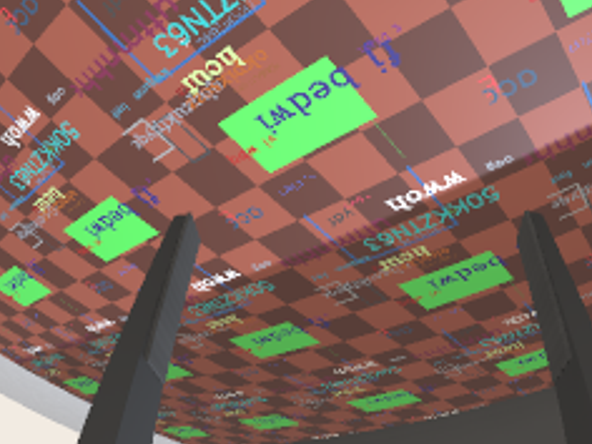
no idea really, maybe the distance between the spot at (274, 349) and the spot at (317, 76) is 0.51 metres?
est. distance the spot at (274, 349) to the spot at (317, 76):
0.47 metres
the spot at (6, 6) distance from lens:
0.35 metres
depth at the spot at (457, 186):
0.44 metres
